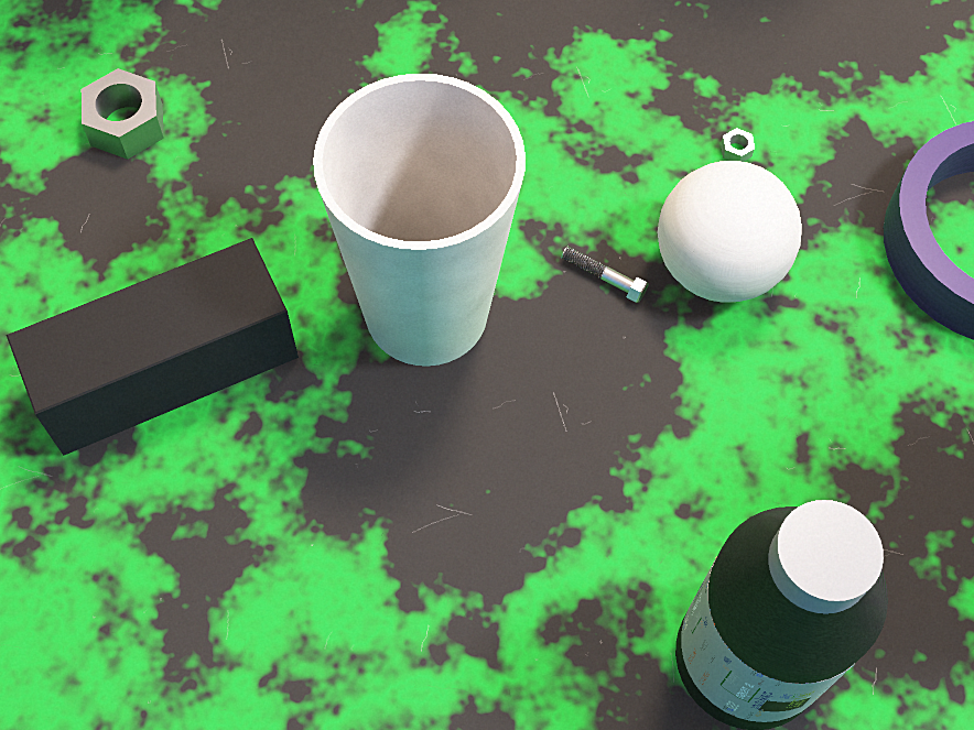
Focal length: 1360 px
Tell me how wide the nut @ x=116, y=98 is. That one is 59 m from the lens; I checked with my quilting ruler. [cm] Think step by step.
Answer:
59 m can't be right, so I'll go by the picture.
Distance ≈ 58.8 cm
Edges: (86, 133), (159, 93)
Apparent span = √((159 − 86)² + (133 − 93)²) = 83 px
Actual span = distance × apparent span ÷ focal length = 58.8 × 83 ÷ 1360 = 3.6 cm
